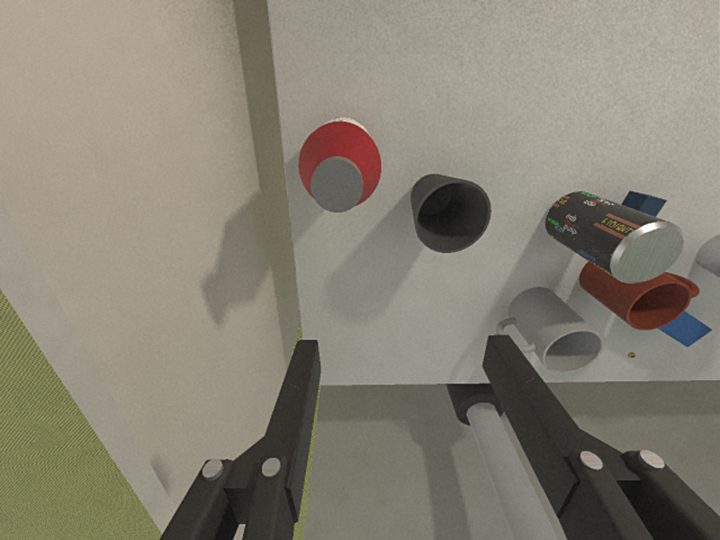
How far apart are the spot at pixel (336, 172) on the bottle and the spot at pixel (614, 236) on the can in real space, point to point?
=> Around 29 cm
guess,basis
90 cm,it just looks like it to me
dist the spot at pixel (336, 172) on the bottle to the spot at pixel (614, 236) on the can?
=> Around 29 cm
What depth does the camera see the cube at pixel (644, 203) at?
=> Around 36 cm
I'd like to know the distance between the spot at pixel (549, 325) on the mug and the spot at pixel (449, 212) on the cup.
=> Around 20 cm
